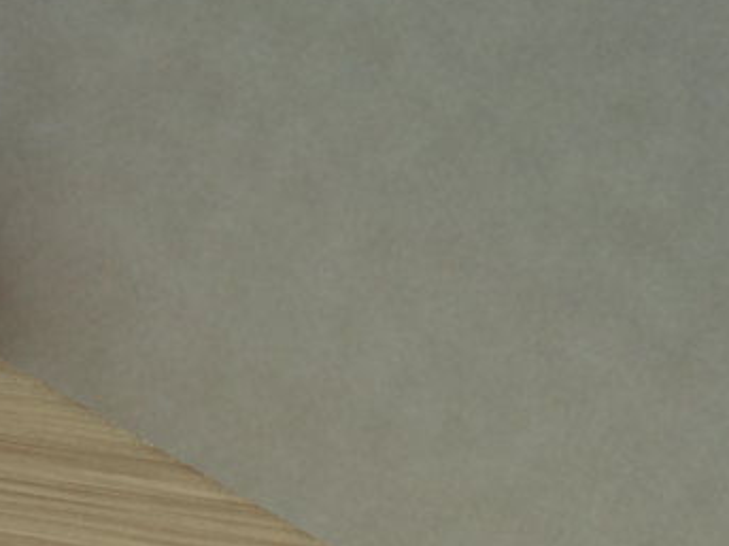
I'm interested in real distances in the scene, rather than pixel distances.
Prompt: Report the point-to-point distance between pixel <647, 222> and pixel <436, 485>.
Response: 0.067 meters.

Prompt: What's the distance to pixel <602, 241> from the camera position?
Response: 0.333 meters.

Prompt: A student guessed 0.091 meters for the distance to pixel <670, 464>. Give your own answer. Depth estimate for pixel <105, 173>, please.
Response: 0.445 meters.

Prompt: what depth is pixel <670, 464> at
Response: 0.328 meters.

